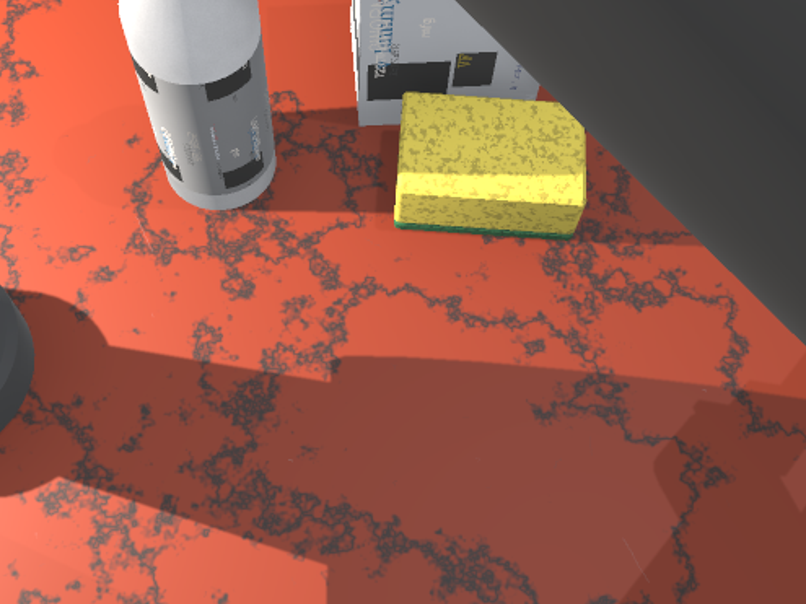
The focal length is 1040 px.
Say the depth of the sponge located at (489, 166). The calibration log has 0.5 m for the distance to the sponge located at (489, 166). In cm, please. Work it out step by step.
Distance ≈ 50.0 cm (given)
There's nothing to calculate: the depth is 50.0 cm.
